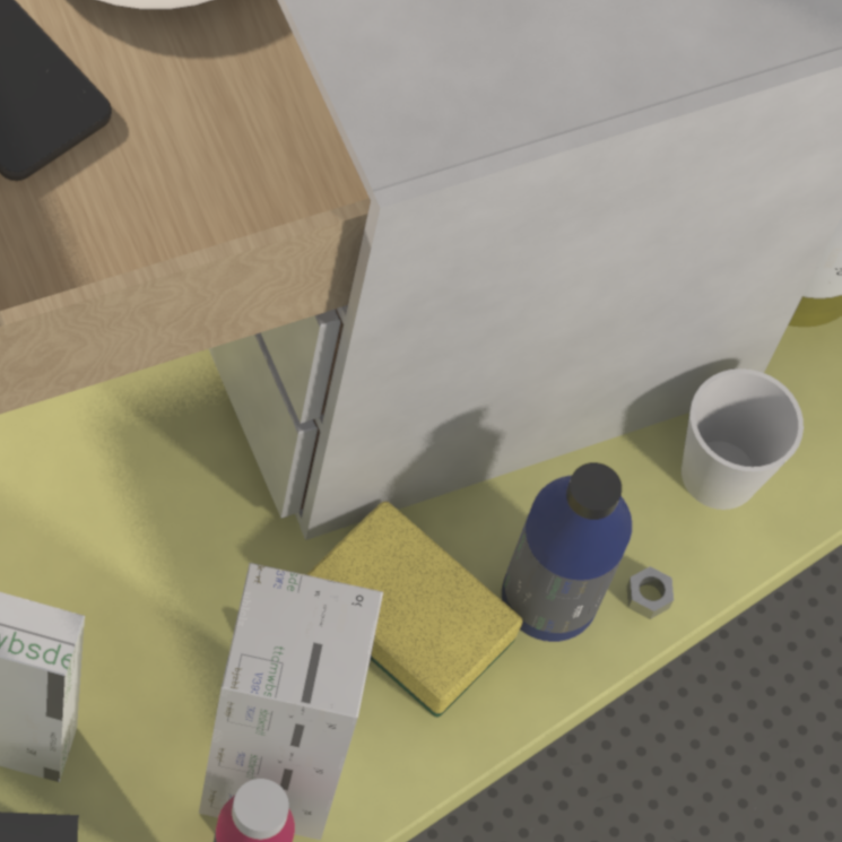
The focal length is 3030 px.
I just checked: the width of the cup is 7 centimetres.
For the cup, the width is 7 centimetres.
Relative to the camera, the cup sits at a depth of 151 centimetres.
